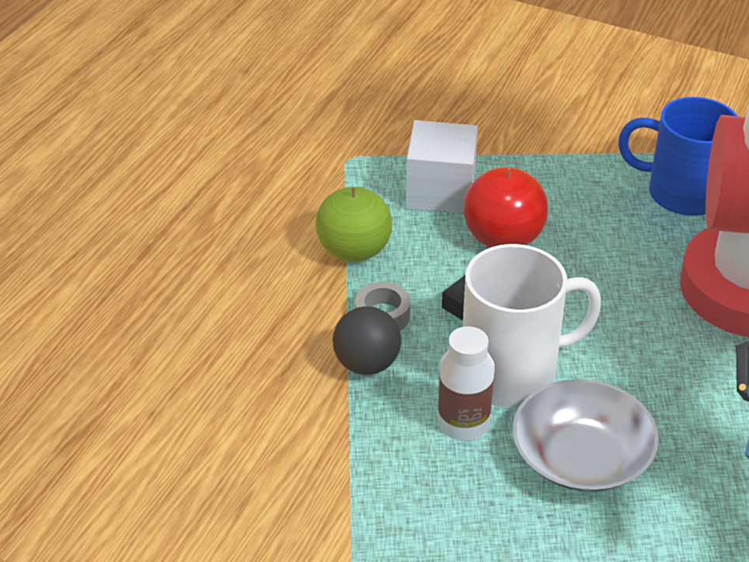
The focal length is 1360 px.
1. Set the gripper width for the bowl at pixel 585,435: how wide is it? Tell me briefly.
That'd be about 11.4 centimeters.
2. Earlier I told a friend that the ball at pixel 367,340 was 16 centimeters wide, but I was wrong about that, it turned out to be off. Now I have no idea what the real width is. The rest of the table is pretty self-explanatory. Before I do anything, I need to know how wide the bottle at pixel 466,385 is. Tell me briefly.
It's about 4.1 centimeters across.
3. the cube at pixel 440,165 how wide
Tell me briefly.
Around 6.3 centimeters across.
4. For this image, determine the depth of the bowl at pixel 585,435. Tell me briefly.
Somewhere near 109.6 centimeters.
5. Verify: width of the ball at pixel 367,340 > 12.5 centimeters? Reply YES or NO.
NO.
